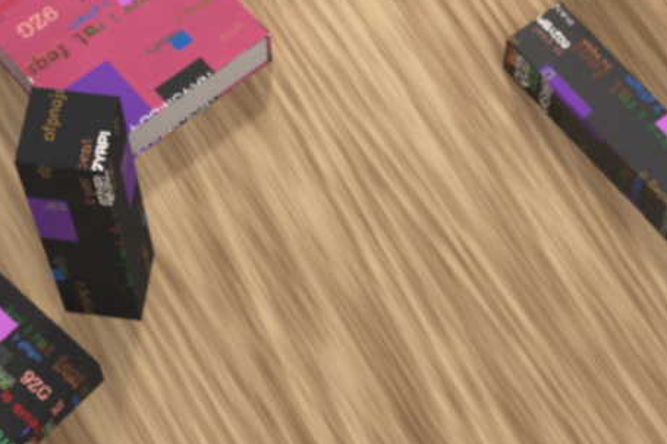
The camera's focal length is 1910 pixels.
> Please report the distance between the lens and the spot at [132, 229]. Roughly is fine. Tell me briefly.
Roughly 106 cm.
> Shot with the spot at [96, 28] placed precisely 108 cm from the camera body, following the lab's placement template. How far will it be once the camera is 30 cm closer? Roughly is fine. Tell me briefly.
That would be 78 cm.
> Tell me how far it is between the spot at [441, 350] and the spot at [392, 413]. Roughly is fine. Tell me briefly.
It comes to 4 cm.
